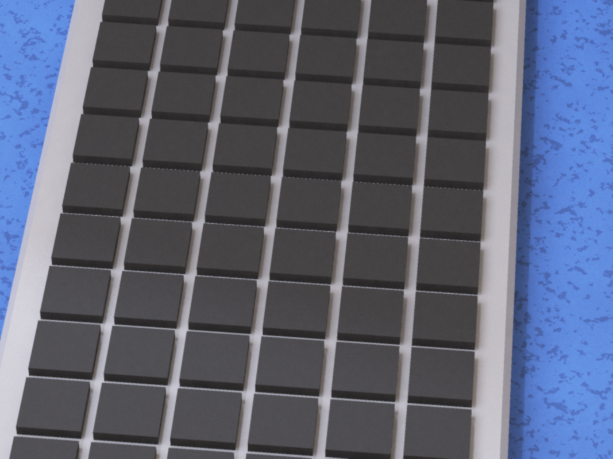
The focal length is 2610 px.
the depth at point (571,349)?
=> 68 cm, roughly.
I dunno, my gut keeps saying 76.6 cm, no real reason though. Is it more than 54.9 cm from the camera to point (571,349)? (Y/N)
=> Y.
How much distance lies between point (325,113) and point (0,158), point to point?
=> About 9.2 cm apart.
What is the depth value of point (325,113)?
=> Its depth is about 71.6 cm.
